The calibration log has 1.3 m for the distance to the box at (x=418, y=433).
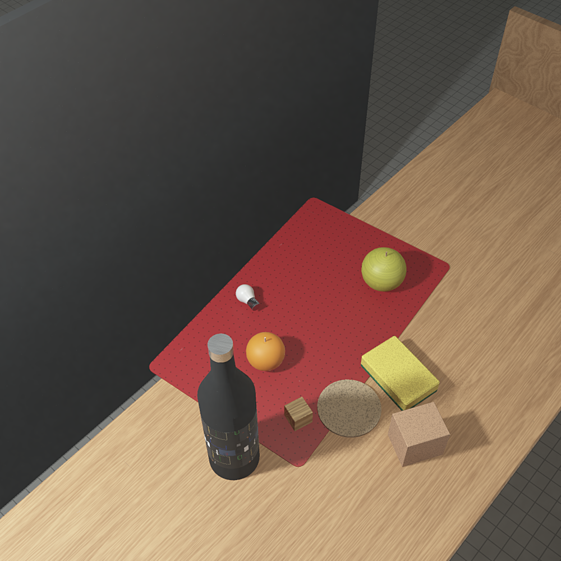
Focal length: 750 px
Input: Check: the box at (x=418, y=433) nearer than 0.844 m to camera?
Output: no
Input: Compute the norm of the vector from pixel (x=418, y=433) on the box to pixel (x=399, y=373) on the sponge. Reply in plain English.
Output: Straight line: 0.156 m.
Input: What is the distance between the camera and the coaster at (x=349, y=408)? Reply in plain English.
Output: The depth is 1.415 m.
